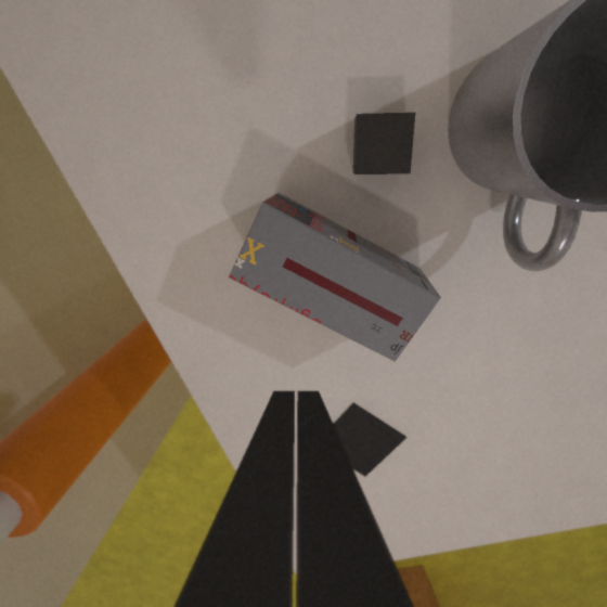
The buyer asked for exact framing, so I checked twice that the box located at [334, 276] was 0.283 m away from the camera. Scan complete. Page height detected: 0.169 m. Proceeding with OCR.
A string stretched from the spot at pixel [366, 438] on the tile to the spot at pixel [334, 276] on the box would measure 0.237 m.
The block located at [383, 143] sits 0.282 m from the camera.
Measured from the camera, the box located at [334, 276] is 0.283 m away.
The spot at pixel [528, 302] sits 0.361 m from the camera.
